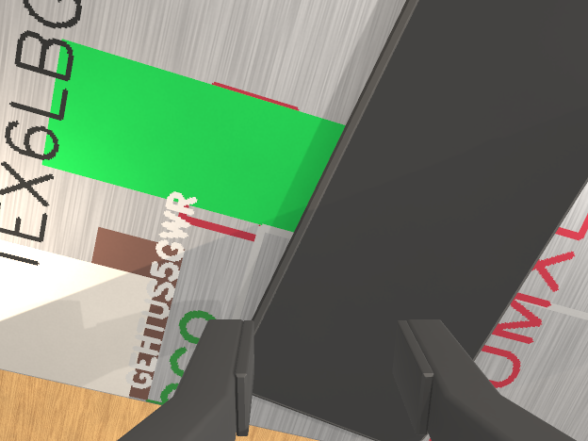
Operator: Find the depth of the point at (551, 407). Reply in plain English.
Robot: Somewhere near 16.5 cm.
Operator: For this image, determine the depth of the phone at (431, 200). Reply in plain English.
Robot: The phone at (431, 200) sits about 13.4 cm away.
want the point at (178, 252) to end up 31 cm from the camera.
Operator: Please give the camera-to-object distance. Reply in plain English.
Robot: About 14.3 cm from the camera.
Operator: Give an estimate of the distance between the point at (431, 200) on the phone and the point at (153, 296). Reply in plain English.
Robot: Straight line: 9.2 cm.
